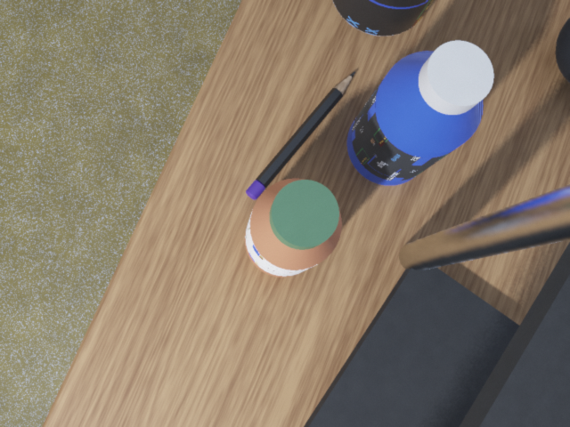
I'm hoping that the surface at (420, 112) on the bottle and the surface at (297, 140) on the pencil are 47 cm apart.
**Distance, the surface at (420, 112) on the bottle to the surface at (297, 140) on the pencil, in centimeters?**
The Euclidean distance from the surface at (420, 112) on the bottle to the surface at (297, 140) on the pencil measures 10.6 cm.

